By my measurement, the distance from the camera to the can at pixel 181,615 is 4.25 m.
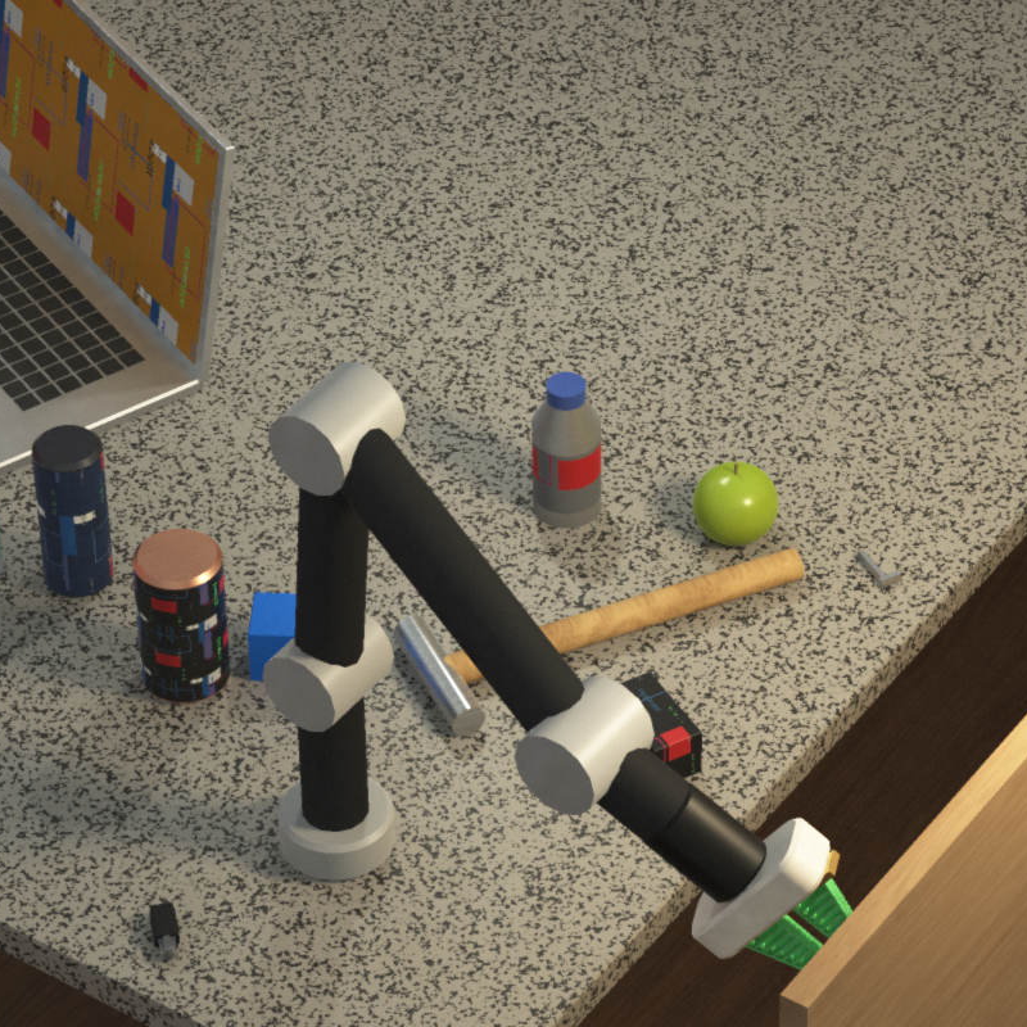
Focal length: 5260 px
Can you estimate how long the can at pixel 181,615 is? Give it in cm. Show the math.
Distance = 425.0 cm, as given
Edges: (175, 529), (187, 703)
Apparent size = sqrt((187 - 175)^2 + (703 - 529)^2) = 174 px
Actual size = distance * apparent size / focal length = 425.0 * 174 / 5260 = 14.1 cm
